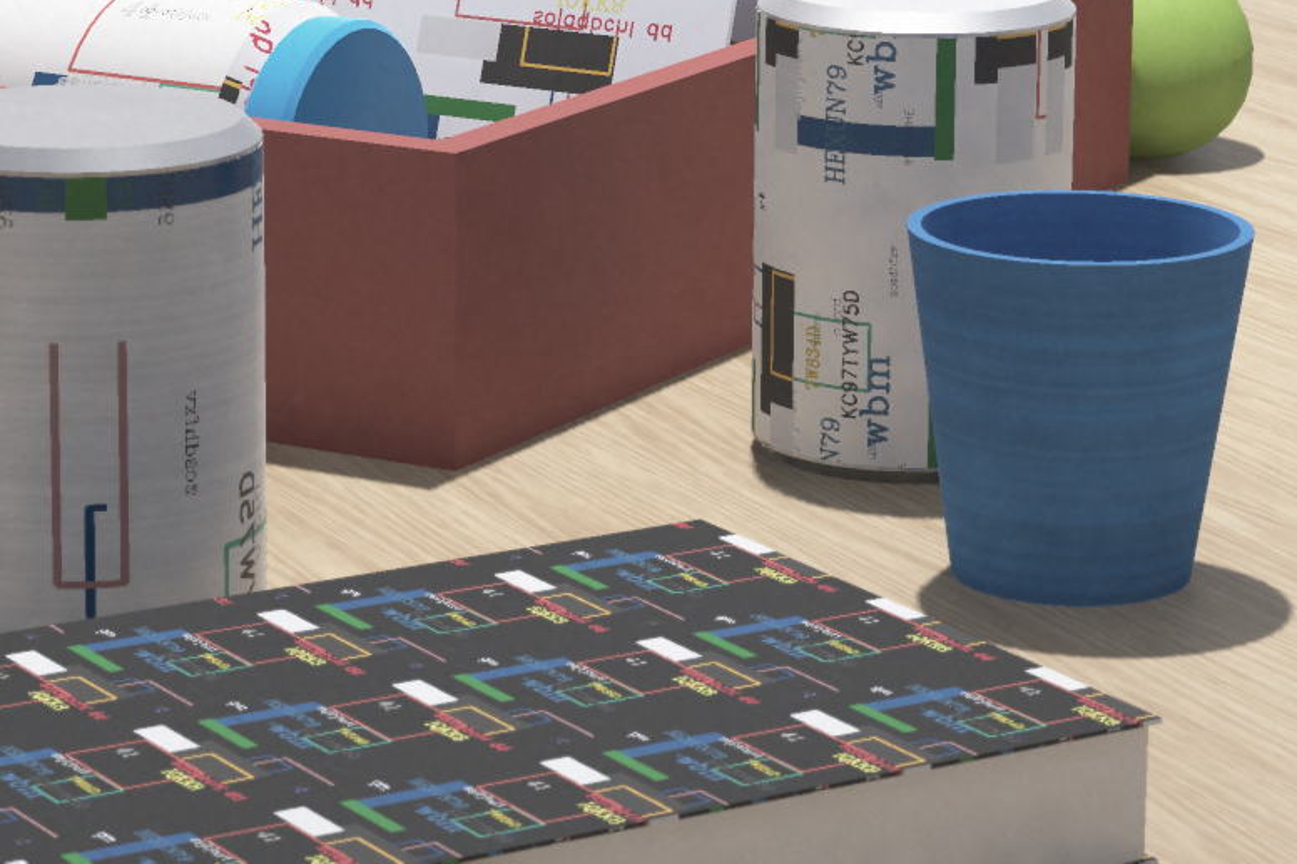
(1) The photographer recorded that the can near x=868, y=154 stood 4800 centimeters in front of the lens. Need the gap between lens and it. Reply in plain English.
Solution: About 119.4 centimeters, going by the photo. Is 4800 centimeters a typo?
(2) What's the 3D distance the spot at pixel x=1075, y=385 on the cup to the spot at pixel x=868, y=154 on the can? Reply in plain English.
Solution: approx 11.3 centimeters
